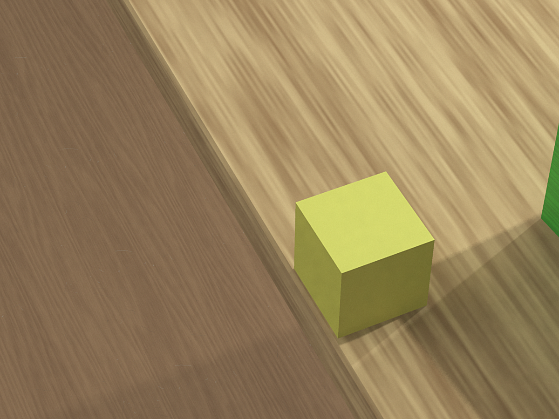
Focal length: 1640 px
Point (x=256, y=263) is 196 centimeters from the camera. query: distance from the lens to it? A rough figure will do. Depth: 196 centimeters.
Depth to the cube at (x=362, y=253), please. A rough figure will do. It's 75 centimeters away.
